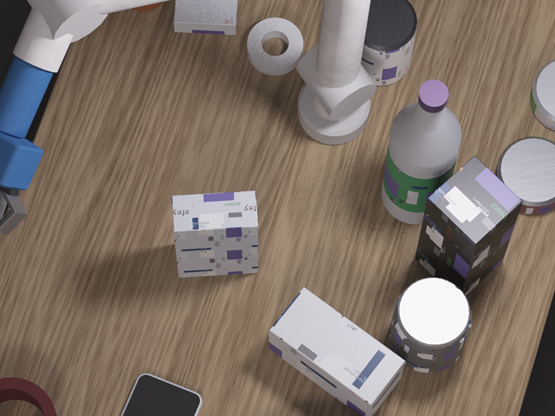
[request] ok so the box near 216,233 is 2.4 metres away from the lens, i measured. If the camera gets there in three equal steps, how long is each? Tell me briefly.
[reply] That would be 0.8 metres.
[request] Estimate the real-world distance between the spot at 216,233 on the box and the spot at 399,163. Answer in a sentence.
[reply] A string stretched from the spot at 216,233 on the box to the spot at 399,163 would measure 0.21 metres.
